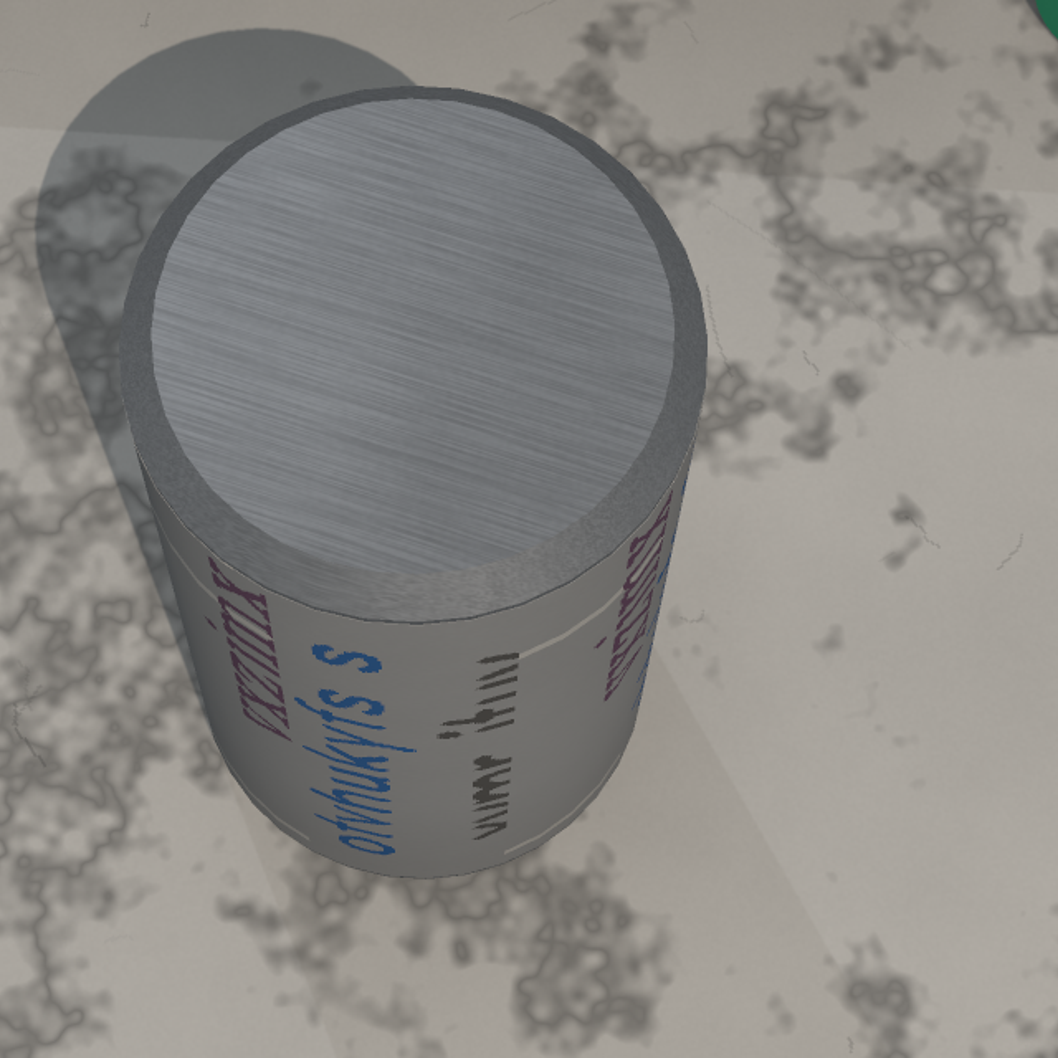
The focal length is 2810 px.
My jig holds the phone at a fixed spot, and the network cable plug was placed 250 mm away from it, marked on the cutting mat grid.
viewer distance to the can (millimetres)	305
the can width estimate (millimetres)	65
